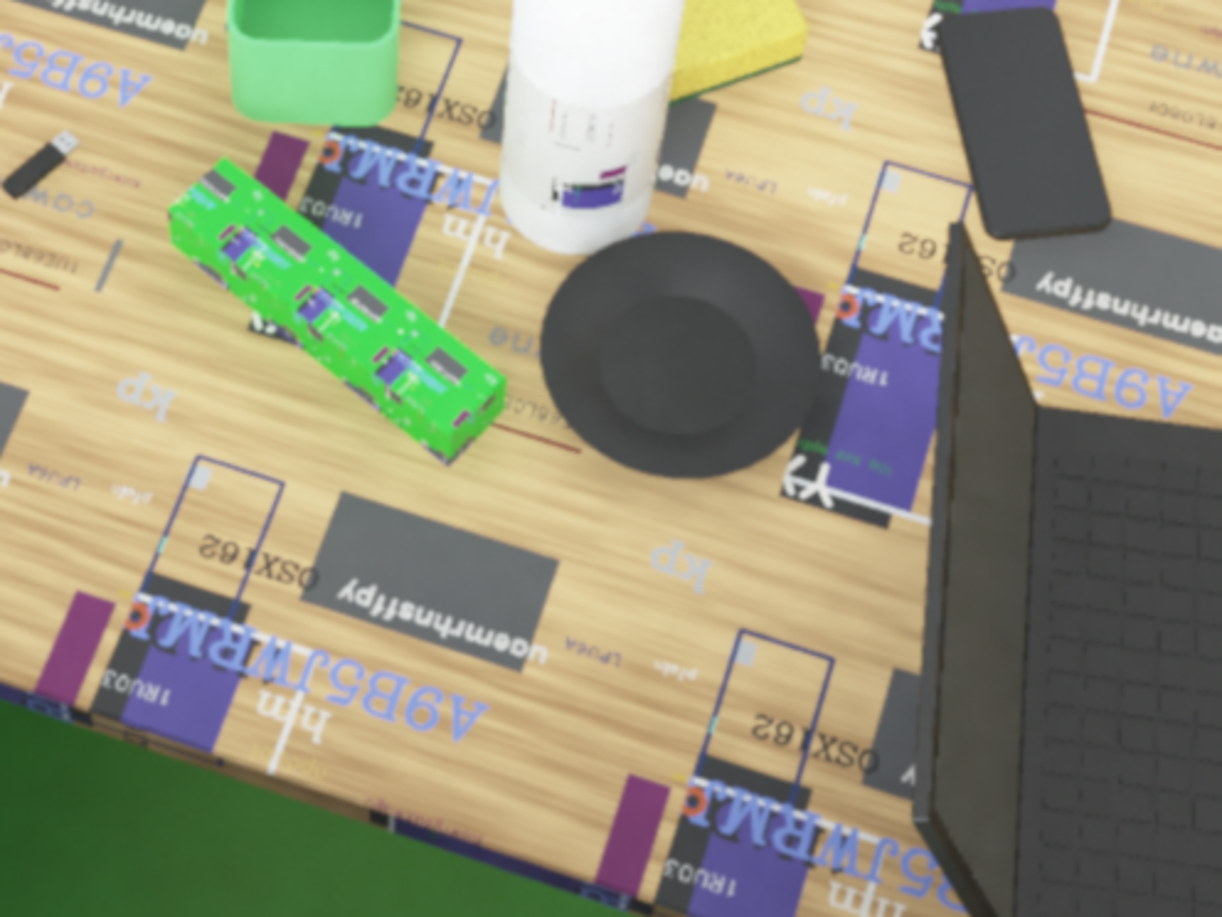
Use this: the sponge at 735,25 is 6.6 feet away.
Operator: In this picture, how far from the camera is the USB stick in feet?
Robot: That's 6.6 feet.
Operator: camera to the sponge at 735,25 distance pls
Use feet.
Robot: The depth is 6.6 feet.
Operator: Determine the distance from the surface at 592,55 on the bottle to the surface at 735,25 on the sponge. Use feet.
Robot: I get 0.9 feet.
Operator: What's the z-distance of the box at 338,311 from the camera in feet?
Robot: 6.2 feet.
